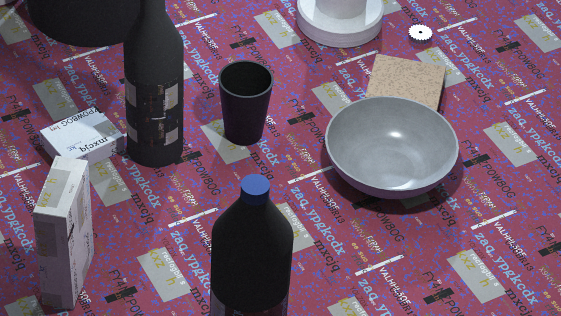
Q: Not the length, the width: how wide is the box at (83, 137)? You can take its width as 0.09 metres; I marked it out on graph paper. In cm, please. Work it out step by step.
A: True size ≈ 9.0 cm (given)
Answer: 9.0 cm
